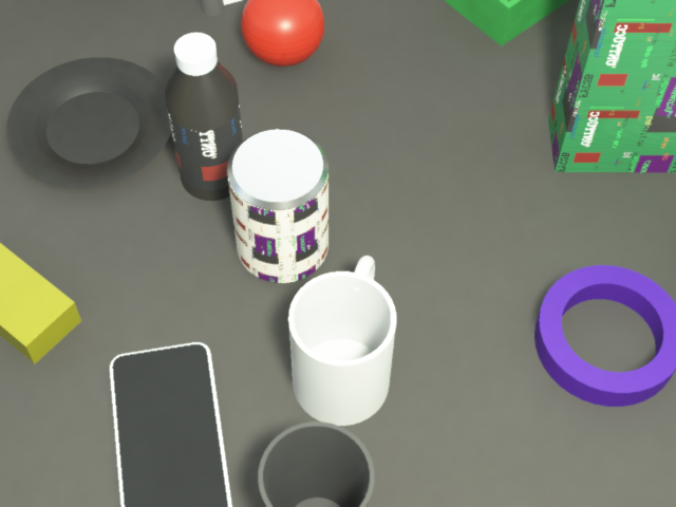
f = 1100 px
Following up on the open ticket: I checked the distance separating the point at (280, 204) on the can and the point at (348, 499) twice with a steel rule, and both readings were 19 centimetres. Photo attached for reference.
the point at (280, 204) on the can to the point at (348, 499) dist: 19 centimetres
